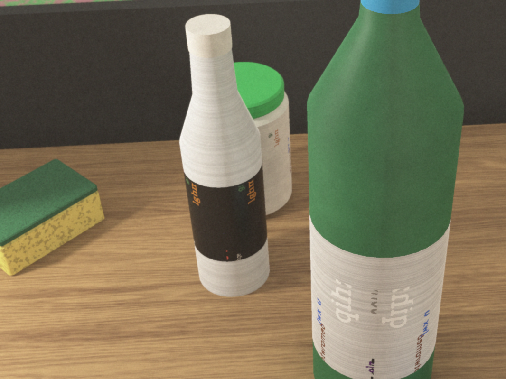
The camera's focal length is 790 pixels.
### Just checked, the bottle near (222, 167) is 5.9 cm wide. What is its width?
5.9 cm

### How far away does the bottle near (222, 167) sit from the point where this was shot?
58 cm

